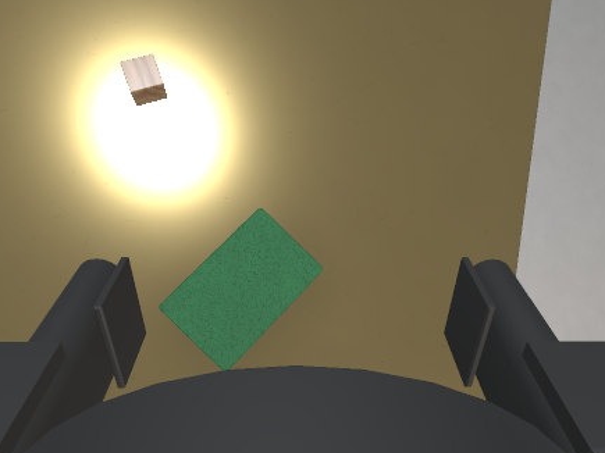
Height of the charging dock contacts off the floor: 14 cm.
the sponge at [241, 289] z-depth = 36.4 cm.
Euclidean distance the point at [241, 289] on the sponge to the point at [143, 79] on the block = 19 cm.
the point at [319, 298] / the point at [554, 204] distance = 136.2 cm.
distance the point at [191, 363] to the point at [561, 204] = 147.2 cm.
